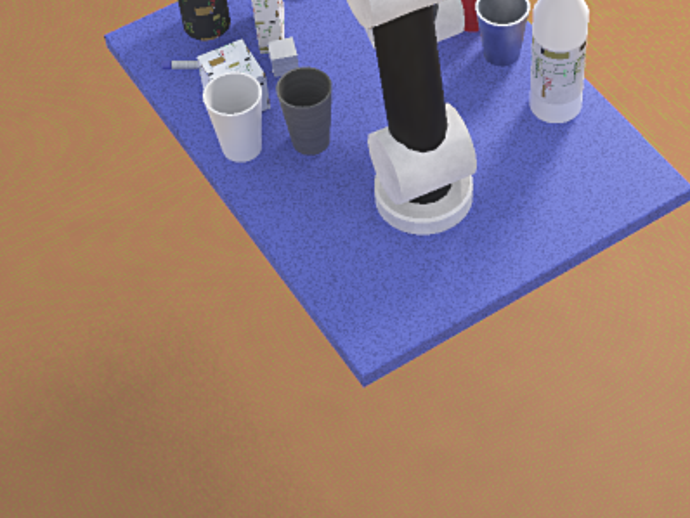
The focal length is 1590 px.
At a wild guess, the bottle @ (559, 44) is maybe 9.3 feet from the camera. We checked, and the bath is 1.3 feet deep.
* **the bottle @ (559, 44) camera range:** 7.1 feet
